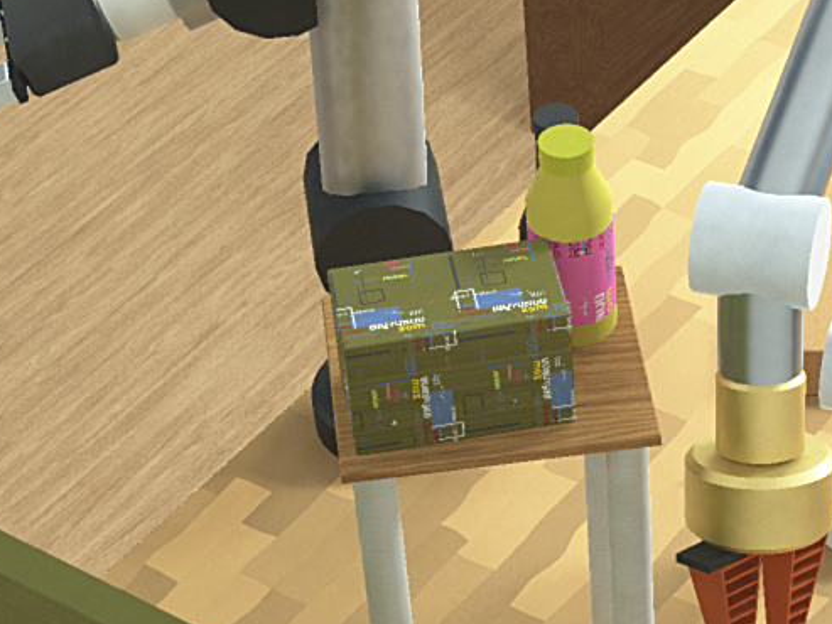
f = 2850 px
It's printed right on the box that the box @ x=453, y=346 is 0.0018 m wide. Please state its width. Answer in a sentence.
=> It looks closer to 0.12 m, so I'd double-check that 0.0018 m.
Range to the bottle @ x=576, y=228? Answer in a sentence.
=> It's roughly 1.54 m from the lens.
